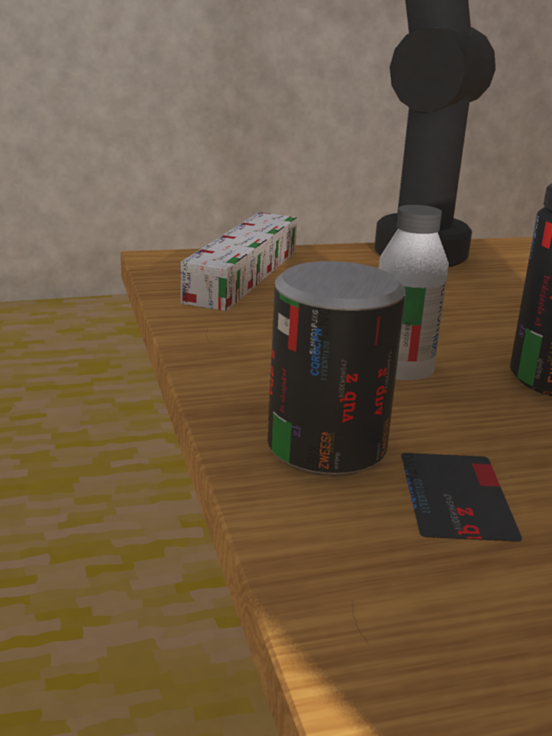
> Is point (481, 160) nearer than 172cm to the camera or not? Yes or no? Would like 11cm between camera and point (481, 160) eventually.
No.
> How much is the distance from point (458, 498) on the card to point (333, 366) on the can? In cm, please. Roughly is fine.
10
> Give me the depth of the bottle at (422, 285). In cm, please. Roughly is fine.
58
